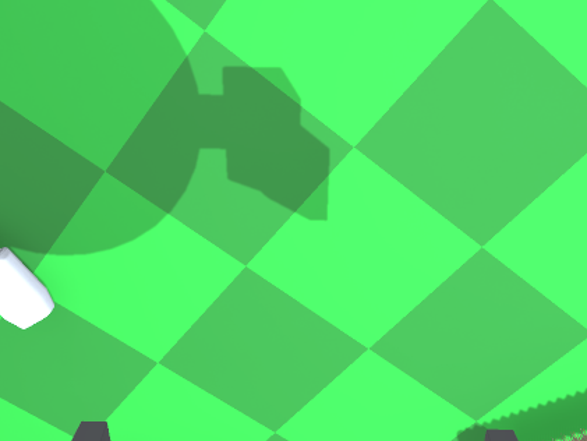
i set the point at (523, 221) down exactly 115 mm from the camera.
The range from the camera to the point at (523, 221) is 115 mm.
